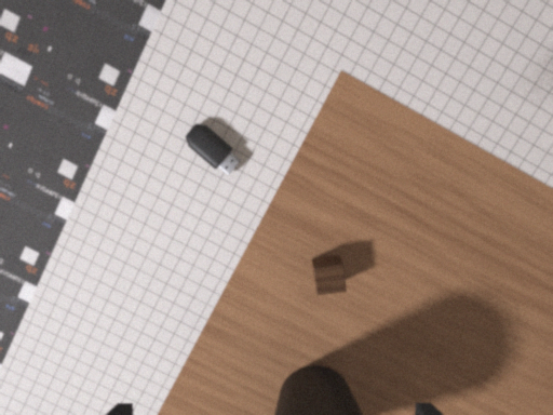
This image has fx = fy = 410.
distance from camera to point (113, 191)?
It's about 0.303 m away.
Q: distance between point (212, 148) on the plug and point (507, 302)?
roughly 0.25 m
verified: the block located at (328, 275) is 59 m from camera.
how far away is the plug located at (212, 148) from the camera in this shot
Roughly 0.285 m from the viewpoint.
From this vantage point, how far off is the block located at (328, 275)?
59 m can't be right. It looks like about 0.29 m.
